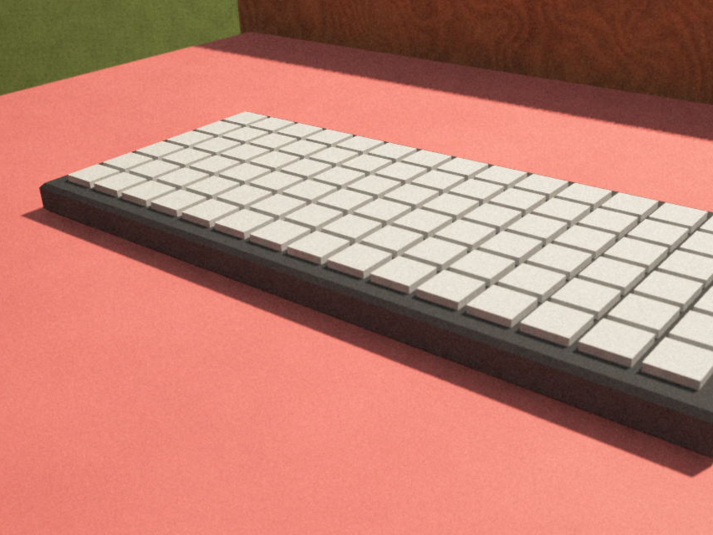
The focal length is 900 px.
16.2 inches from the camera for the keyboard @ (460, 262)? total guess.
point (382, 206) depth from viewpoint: 13.9 inches
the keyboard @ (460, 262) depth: 12 inches
